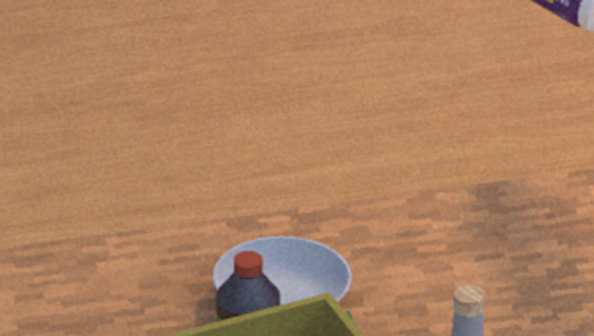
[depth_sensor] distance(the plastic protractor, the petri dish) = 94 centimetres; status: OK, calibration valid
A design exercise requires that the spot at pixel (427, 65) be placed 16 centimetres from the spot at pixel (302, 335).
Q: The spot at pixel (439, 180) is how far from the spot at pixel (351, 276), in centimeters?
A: Approx. 159 centimetres.
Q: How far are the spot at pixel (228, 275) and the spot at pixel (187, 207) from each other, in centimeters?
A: Approx. 150 centimetres.
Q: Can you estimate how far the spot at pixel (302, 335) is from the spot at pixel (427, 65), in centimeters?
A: Approx. 204 centimetres.
